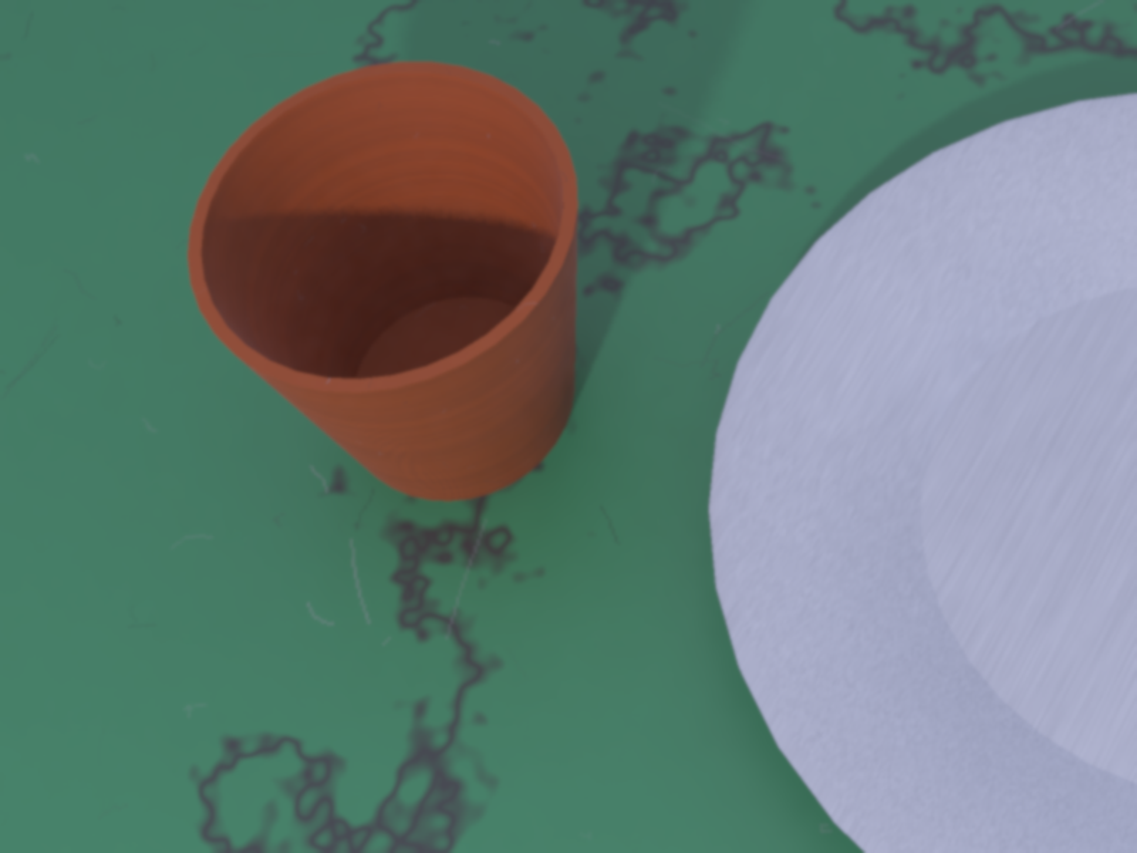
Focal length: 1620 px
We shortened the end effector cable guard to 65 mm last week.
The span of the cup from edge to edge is 81 mm.
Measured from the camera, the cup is 407 mm away.
